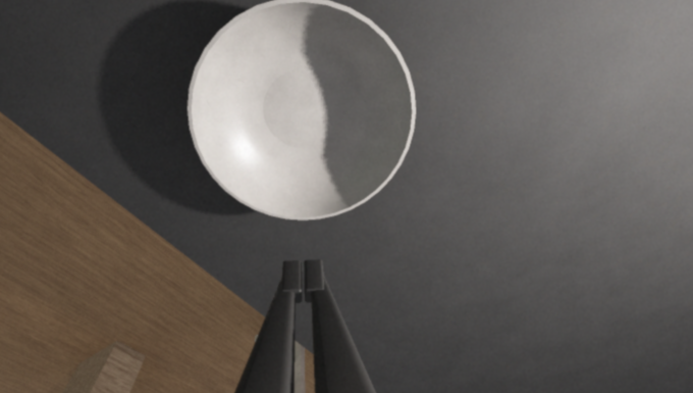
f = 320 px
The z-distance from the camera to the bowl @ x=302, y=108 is 30.9 centimetres.
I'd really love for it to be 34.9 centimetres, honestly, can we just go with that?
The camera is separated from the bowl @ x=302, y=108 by 30.9 centimetres.
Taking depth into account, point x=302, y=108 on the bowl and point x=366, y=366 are 46.7 centimetres apart.
